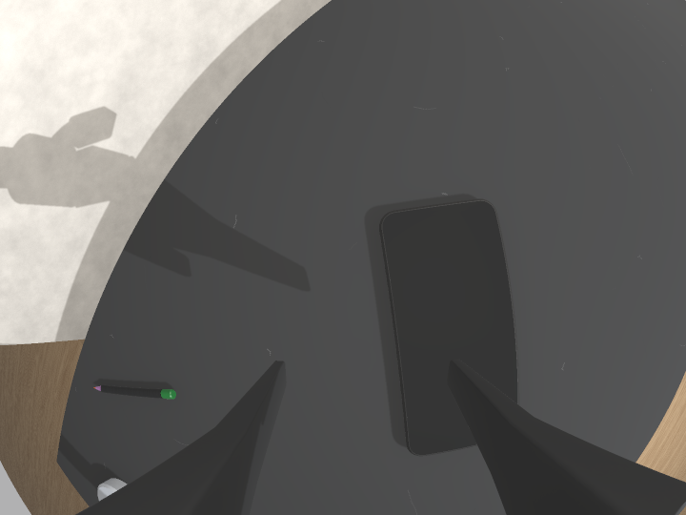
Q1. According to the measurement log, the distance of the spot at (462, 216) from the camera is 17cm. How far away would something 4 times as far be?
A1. 68cm

